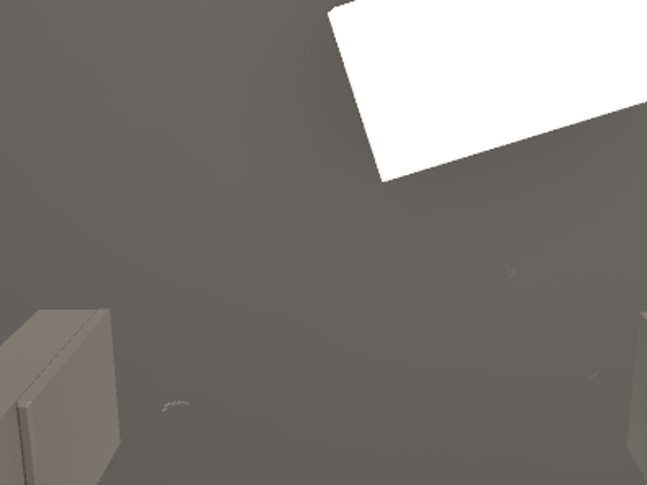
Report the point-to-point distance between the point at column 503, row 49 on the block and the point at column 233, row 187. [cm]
8 cm
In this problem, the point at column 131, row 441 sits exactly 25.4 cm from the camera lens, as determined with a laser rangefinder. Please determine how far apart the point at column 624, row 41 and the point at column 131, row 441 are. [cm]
17 cm
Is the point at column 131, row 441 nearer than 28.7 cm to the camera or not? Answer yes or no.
Yes
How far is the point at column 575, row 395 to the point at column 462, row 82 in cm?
9.9 cm
